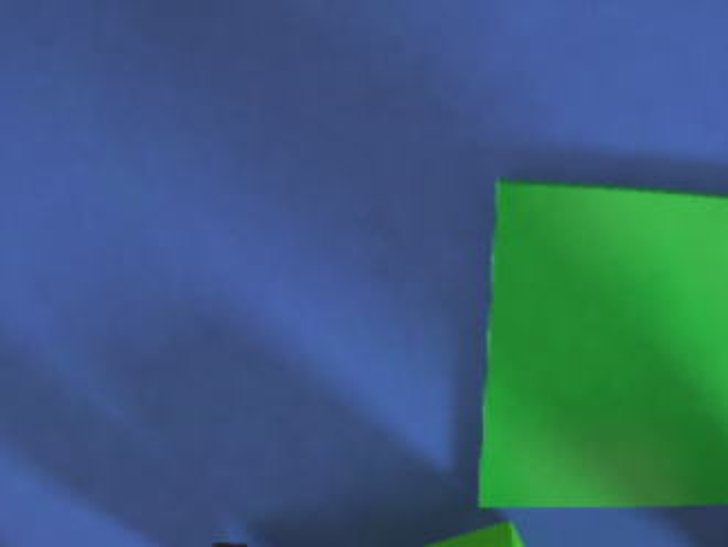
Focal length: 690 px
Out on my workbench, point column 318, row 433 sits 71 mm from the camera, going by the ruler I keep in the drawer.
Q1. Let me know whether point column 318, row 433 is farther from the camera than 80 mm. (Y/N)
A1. N

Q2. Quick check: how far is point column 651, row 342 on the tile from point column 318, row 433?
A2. about 35 mm

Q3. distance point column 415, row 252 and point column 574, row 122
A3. about 18 mm

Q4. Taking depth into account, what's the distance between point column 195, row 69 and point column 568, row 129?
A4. about 33 mm

